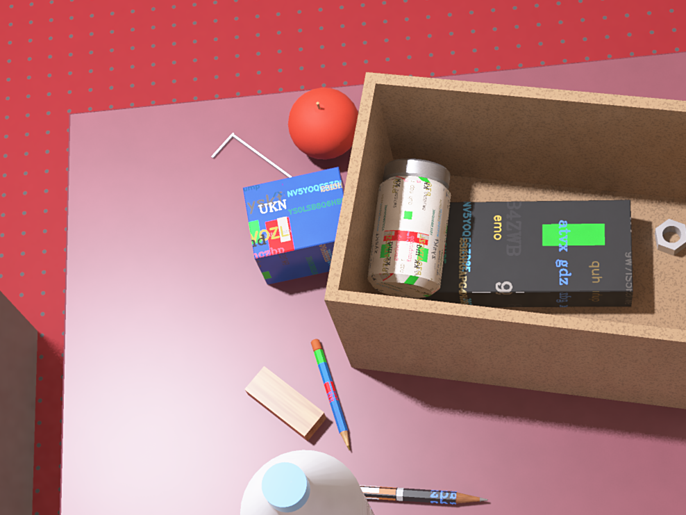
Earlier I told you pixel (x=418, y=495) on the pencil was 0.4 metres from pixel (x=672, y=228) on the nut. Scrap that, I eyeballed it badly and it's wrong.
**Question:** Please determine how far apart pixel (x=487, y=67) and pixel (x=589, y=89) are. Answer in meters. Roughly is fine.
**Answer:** 0.7 metres

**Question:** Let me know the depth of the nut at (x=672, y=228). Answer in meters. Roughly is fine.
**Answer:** 1.4 metres

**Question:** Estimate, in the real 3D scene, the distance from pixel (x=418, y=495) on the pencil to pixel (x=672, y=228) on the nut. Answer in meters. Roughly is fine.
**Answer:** 0.3 metres

